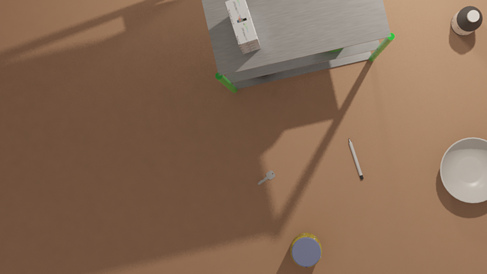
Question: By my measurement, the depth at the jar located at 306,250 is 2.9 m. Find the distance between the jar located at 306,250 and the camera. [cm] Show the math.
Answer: Distance ~ 290.0 cm, as given
There's nothing to calculate: the depth is 290.0 cm.
